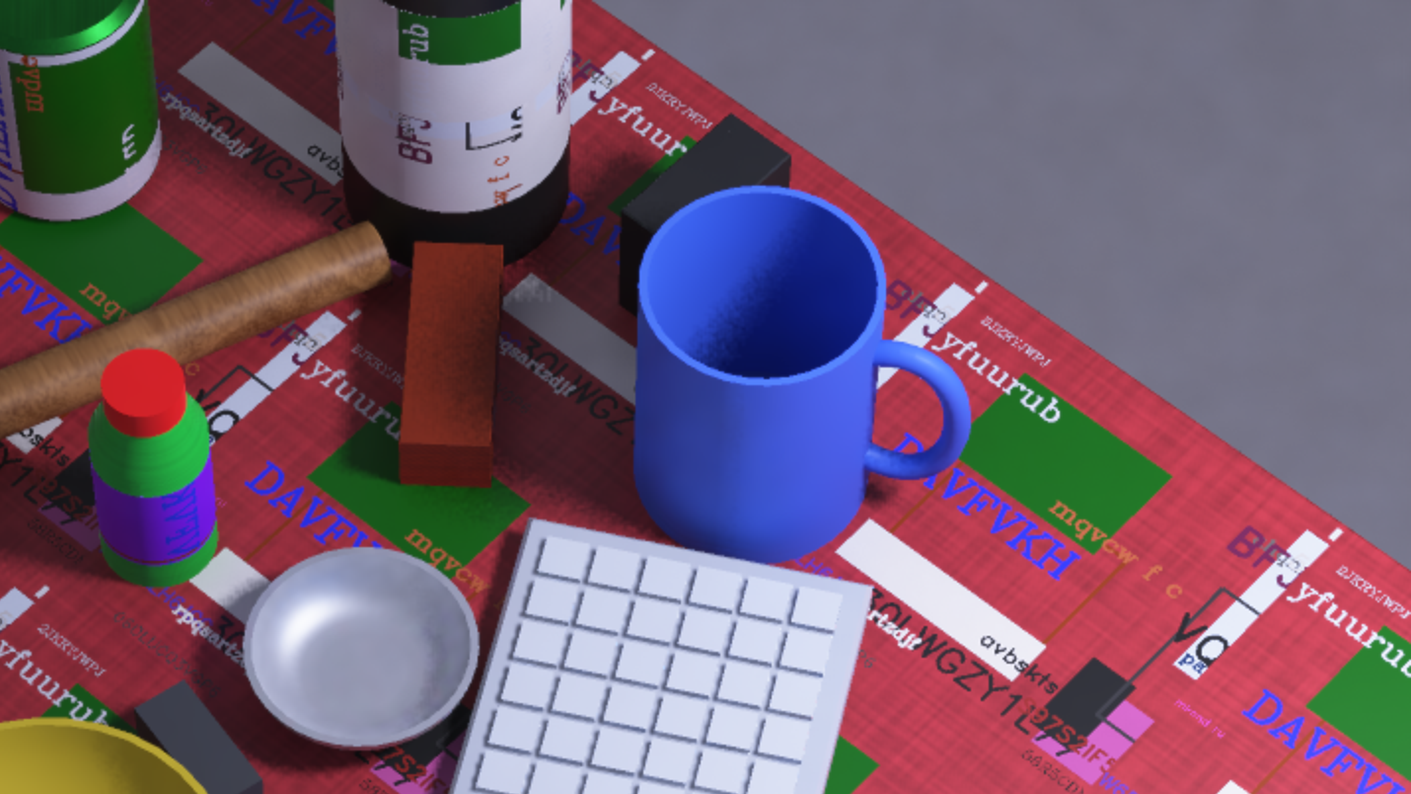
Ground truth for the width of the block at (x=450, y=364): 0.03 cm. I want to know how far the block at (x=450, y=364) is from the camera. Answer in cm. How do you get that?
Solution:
0.03 cm can't be right, so I'll go by the picture.
Physical size ≈ 3.5 cm
Endpoints: (406, 361), (498, 367)
Size in the image = sqrt((498 - 406)^2 + (367 - 361)^2) = 92 px
Focal length ≈ 5360 px
Distance = focal length * physical size / size in the image = 5360 * 3.5 / 92 = 203.9 cm
